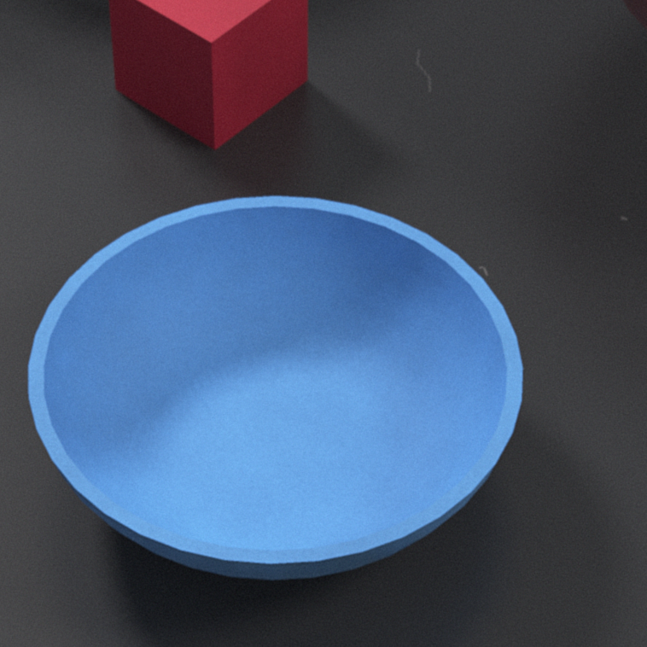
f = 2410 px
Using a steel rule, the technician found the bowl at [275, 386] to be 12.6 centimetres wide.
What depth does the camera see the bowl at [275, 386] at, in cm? about 65.7 centimetres
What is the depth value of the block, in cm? about 70.2 centimetres
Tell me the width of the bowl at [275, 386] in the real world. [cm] 12.6 centimetres
